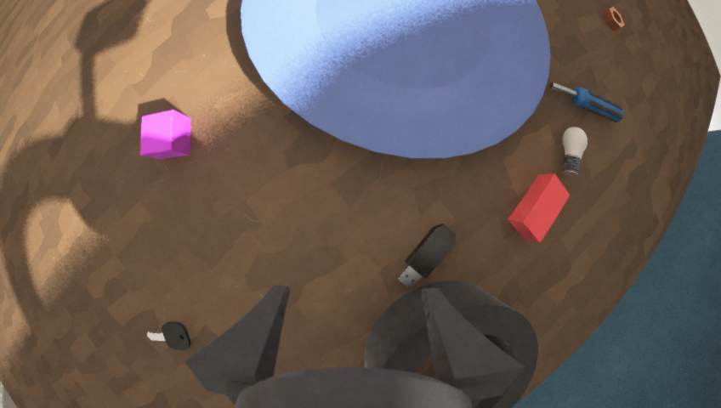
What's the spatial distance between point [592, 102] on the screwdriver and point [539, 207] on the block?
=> That's roughly 11.6 cm.
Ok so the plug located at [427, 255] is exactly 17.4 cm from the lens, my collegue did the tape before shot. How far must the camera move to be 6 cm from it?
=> It works out to 11.4 cm.
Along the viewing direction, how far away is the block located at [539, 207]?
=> 16.8 cm.
